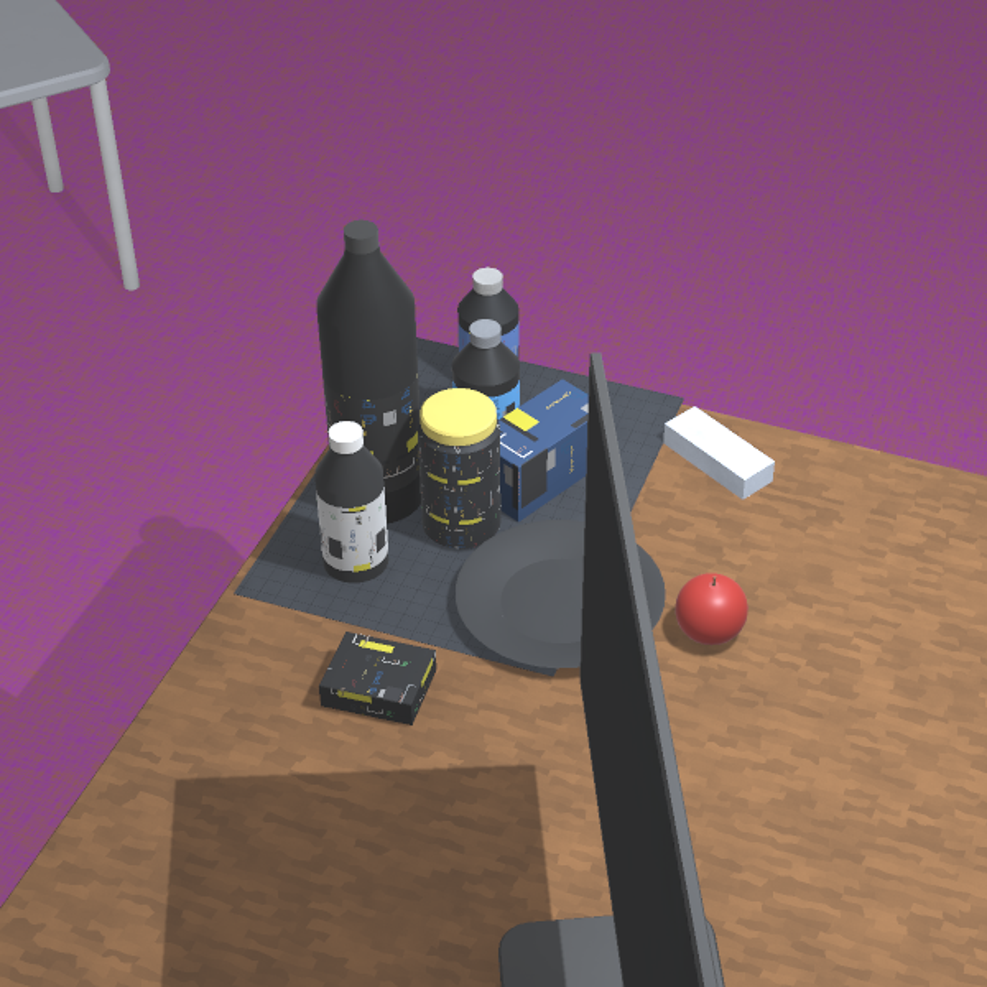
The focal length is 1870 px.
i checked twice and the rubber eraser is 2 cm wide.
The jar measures 7 cm across.
